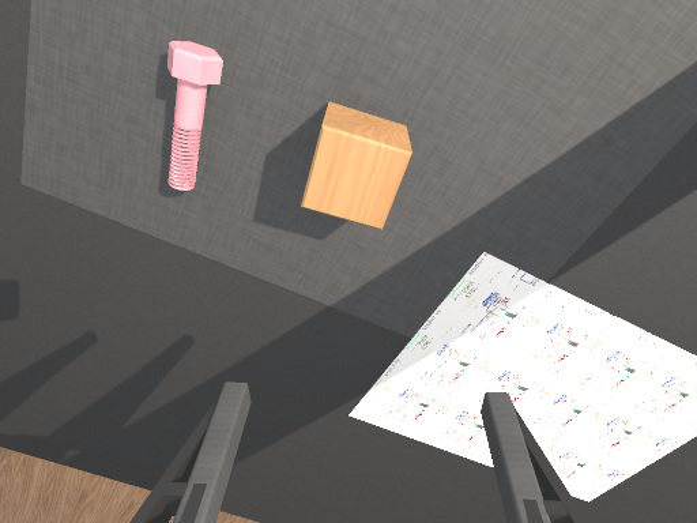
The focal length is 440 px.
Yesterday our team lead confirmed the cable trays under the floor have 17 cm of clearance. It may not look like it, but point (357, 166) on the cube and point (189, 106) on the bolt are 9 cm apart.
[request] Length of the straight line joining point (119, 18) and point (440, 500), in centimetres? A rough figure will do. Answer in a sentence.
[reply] It comes to 48 cm.
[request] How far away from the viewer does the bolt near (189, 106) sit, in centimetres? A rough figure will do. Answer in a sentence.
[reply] It's 22 cm away.
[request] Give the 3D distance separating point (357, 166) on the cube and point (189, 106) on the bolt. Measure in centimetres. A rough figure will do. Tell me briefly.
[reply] According to the information above, 9 cm.
